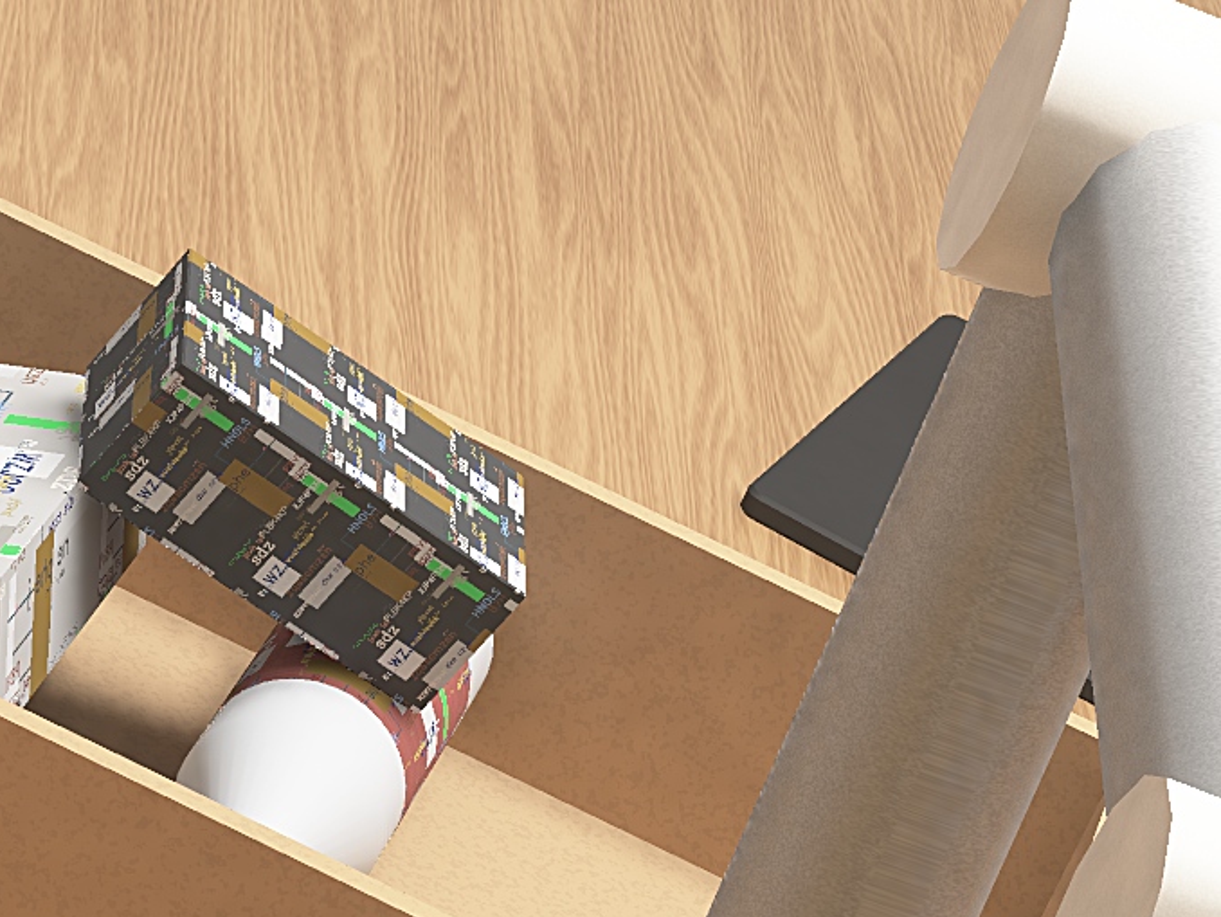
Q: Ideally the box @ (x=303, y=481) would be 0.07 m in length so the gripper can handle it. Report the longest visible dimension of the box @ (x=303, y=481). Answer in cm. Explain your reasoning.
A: Distance from the camera: about 260.6 cm
Endpoints: (104, 347), (502, 620)
Size in the image = sqrt((502 - 104)^2 + (620 - 347)^2) = 483 px
Focal length: about 7380 px
Physical size = distance from the camera * size in the image / focal length = 260.6 * 483 / 7380 = 17.1 cm
